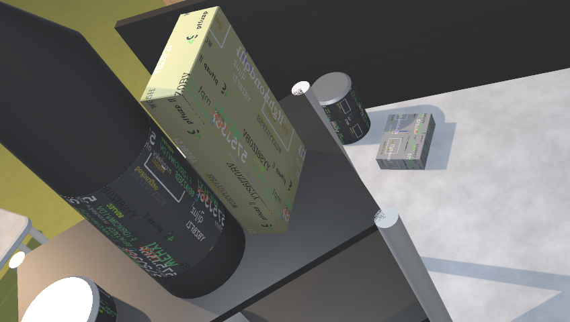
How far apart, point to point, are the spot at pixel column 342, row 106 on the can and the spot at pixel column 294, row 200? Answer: It's about 477 mm.
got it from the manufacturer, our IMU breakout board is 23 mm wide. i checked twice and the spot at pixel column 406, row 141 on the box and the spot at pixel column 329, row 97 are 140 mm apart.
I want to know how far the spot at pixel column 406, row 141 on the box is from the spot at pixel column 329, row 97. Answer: 140 mm, as you mentioned.
